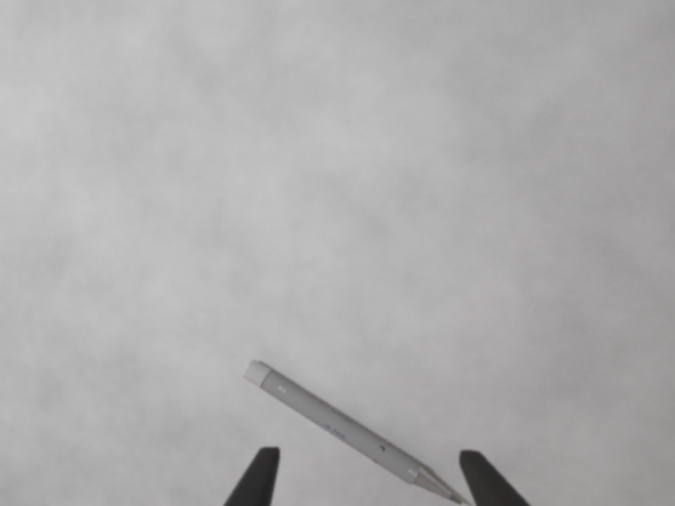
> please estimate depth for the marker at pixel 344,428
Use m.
About 0.218 m from the camera.
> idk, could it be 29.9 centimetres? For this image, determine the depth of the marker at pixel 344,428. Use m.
I'd estimate 0.218 m.
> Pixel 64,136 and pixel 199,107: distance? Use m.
Looks like 0.093 m.
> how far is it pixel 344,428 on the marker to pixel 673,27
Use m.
0.238 m or so.
